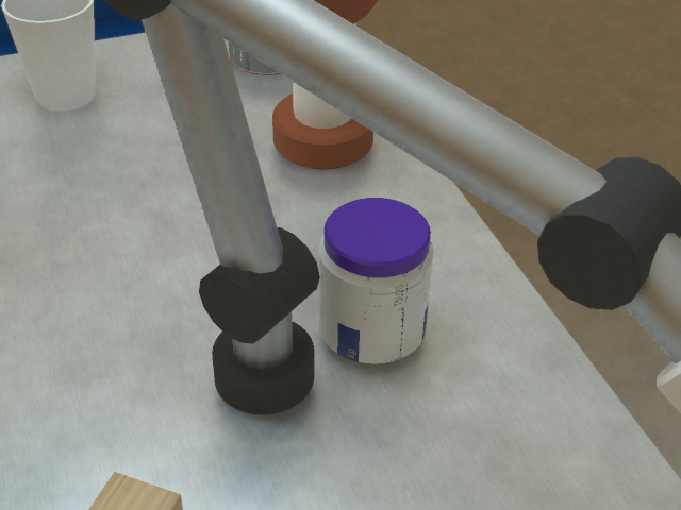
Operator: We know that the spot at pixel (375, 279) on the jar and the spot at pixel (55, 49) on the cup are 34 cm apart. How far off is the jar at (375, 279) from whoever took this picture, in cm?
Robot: 54.1 centimetres
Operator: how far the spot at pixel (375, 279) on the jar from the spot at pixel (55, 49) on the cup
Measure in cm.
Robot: 34 centimetres
